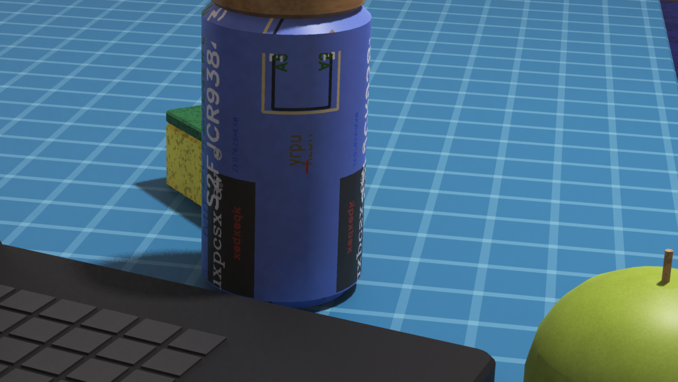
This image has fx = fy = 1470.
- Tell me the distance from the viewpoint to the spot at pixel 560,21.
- Roughly 1103 millimeters.
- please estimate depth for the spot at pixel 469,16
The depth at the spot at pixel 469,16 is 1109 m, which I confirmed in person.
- That 1109 m doesn't fit this picture. I'd estimate 1109 millimeters.
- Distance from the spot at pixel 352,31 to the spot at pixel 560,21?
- Roughly 561 millimeters.
